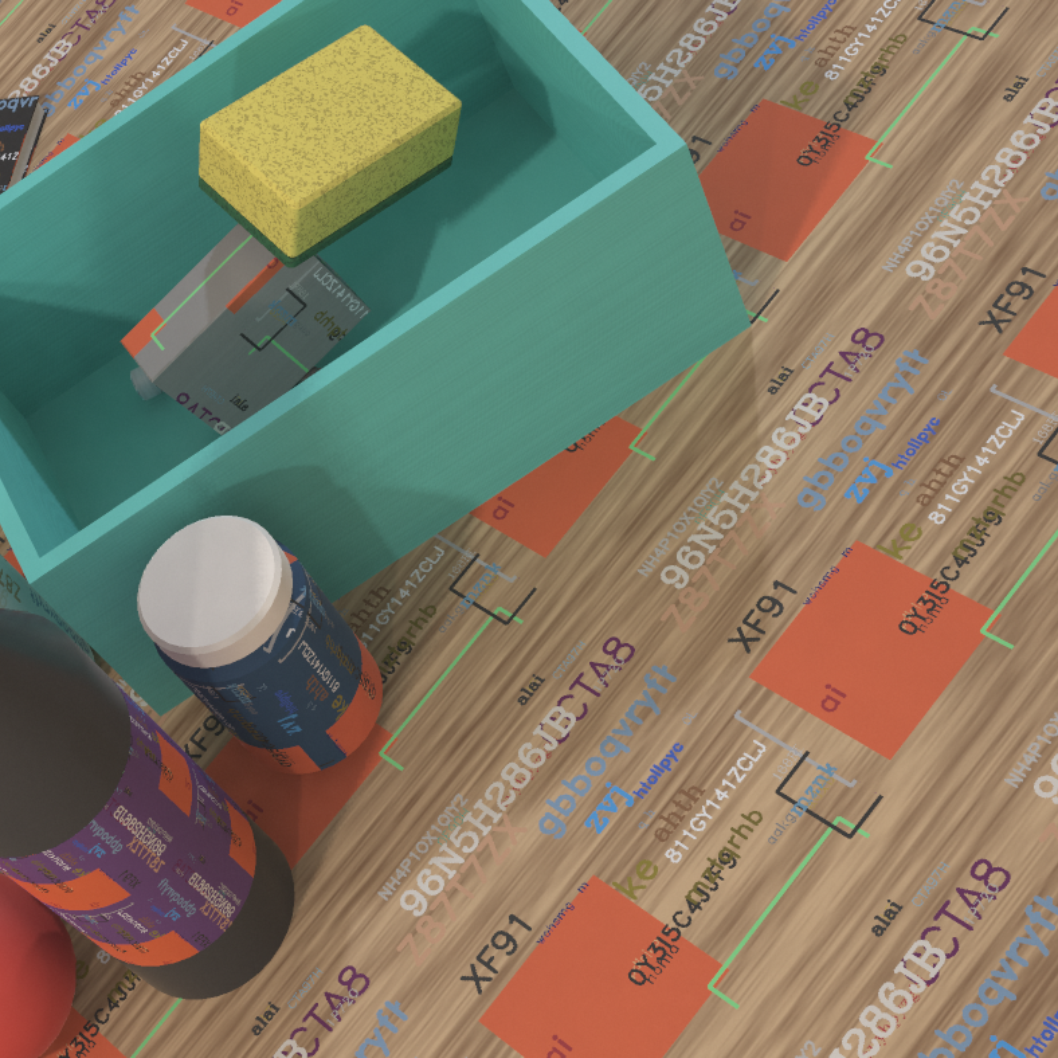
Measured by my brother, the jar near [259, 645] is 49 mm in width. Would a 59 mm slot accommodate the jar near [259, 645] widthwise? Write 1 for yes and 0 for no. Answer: 1
